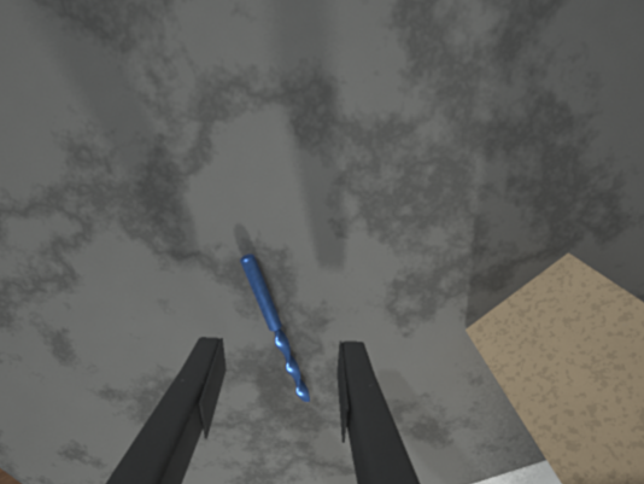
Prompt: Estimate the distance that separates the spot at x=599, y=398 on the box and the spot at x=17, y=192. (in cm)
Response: 21.9cm

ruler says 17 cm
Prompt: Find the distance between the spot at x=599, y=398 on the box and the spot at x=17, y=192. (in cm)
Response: 17cm

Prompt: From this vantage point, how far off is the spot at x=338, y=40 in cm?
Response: 9.8cm

